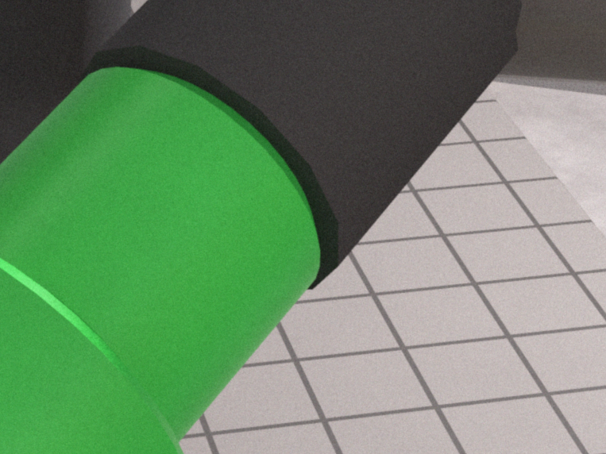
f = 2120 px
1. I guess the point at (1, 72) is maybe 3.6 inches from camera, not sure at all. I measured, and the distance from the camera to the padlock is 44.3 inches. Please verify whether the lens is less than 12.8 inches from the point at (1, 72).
No.
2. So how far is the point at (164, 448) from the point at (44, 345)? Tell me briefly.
My estimate is 0.8 inches.
